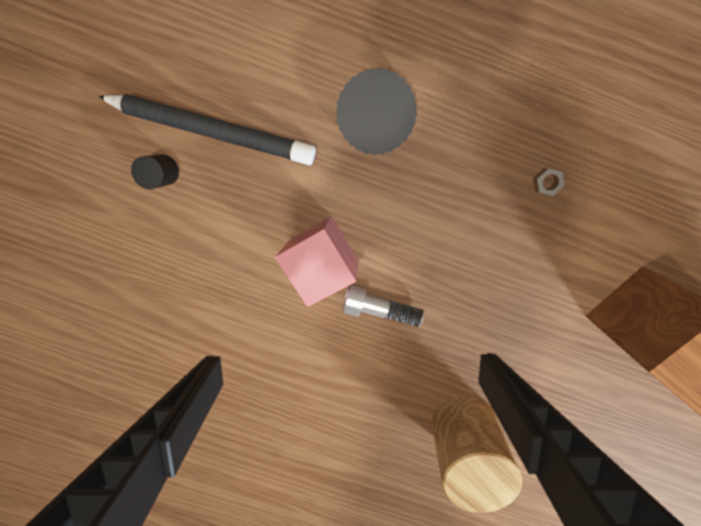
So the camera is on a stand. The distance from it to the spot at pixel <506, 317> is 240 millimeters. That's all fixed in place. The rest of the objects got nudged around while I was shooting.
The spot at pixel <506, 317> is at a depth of 240 millimeters.
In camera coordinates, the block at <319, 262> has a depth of 201 millimeters.
